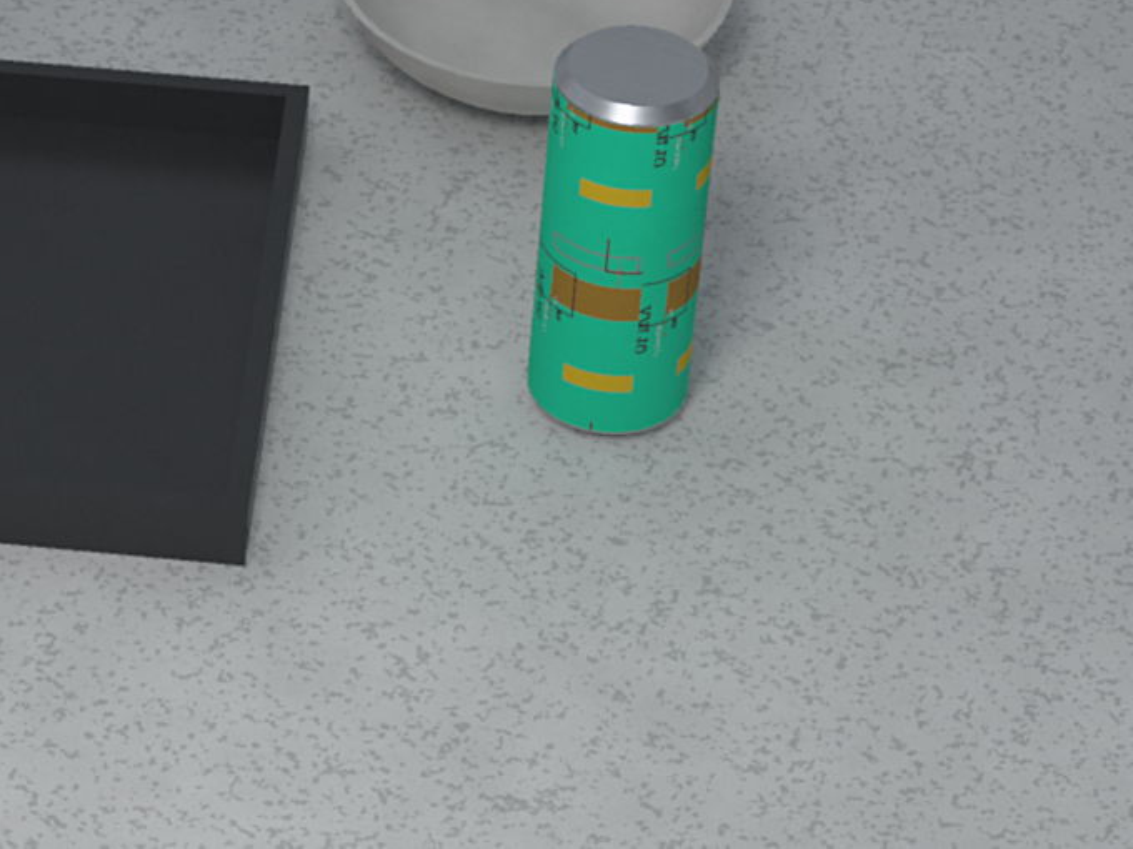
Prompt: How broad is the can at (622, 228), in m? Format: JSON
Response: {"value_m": 0.05}

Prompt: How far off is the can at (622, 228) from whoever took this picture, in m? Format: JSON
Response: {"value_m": 1.9}

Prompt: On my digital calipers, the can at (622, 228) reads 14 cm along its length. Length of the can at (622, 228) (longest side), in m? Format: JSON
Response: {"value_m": 0.14}

